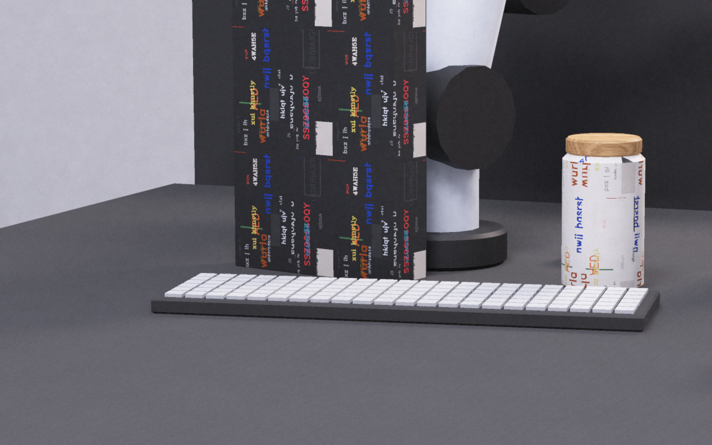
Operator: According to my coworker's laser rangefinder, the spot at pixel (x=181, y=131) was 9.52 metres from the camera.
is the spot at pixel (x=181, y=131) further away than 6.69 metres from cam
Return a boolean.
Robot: true
